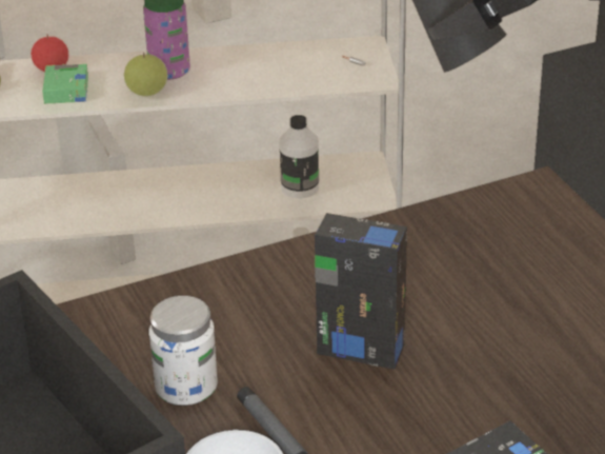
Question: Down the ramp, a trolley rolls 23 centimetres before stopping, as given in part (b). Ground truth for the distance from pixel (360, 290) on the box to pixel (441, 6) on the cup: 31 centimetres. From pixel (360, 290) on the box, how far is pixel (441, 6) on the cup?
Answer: 31 centimetres

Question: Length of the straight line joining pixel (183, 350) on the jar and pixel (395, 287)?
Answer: 22 centimetres

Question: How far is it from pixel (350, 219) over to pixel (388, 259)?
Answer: 6 centimetres

